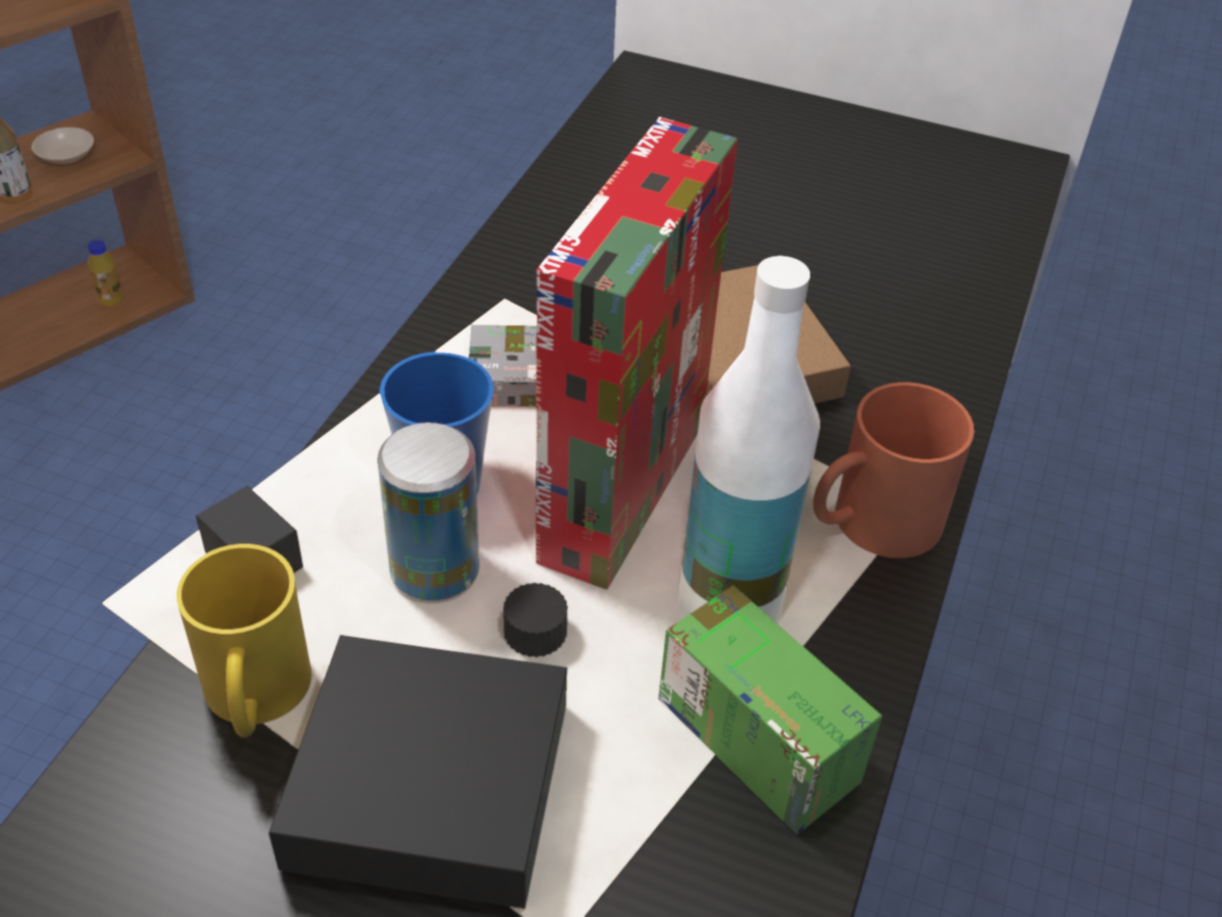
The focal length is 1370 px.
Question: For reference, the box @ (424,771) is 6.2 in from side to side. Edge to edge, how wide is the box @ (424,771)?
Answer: 6.2 in.

